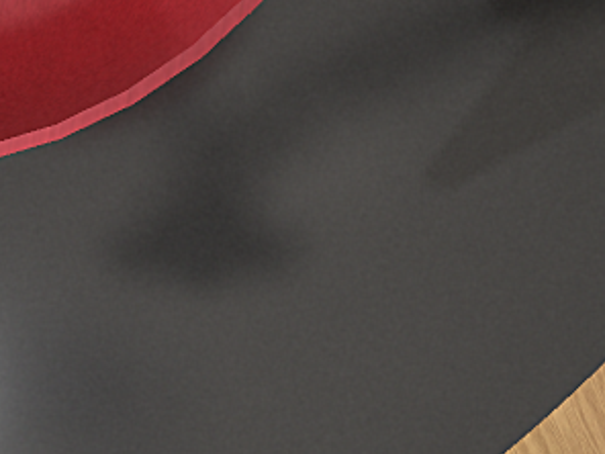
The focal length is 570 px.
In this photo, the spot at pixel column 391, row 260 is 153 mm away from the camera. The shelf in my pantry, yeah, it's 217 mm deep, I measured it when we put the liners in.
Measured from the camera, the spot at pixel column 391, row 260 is 153 mm away.
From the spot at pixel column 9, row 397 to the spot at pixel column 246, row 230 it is 81 mm.
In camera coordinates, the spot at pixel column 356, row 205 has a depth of 148 mm.
